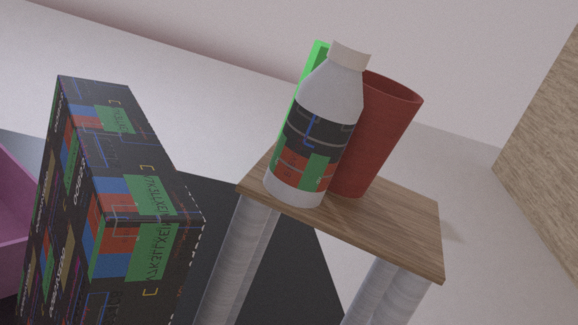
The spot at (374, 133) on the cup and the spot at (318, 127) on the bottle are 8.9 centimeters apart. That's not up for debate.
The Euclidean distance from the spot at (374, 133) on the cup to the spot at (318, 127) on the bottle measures 8.9 centimeters.
